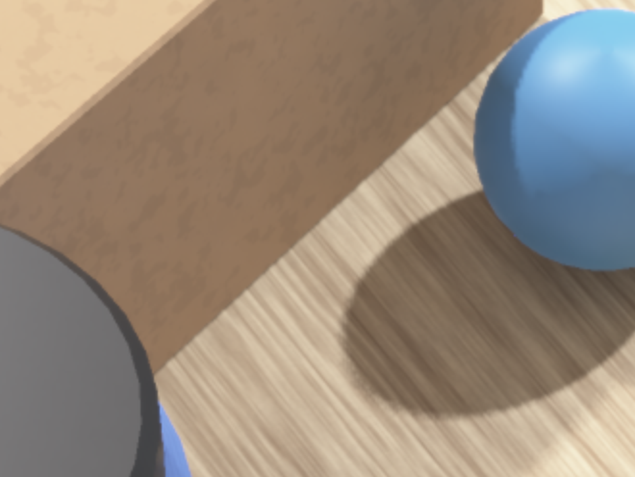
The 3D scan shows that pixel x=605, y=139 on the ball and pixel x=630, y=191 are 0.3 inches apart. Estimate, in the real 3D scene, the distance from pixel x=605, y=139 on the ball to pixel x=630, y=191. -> Straight line: 0.3 inches.
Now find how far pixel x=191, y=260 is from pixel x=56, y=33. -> 1.8 inches
